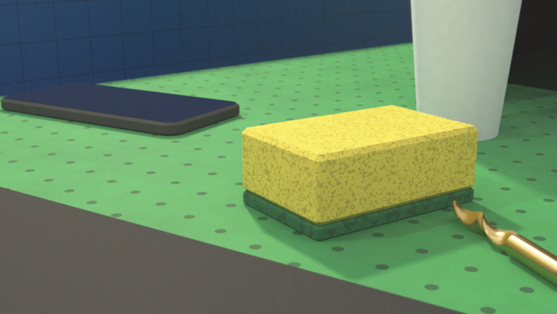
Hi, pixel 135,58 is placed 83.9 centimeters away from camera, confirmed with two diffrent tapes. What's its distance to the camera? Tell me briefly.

The answer is 83.9 centimeters.

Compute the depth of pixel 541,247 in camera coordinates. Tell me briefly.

28.9 centimeters.

